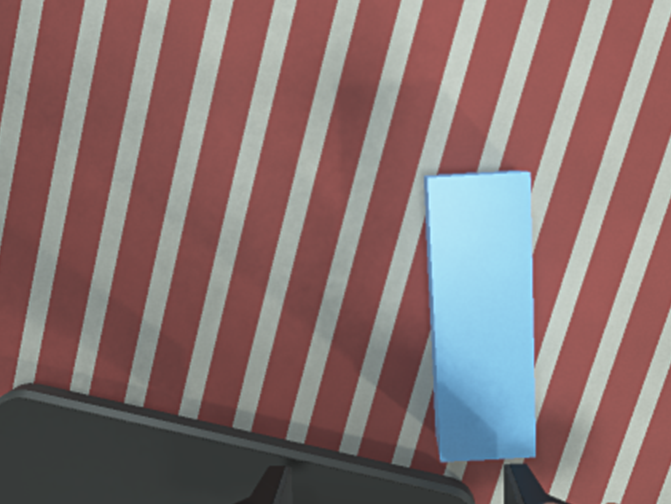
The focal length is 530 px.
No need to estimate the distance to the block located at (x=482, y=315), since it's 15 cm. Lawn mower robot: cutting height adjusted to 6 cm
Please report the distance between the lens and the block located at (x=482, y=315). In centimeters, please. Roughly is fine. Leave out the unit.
15

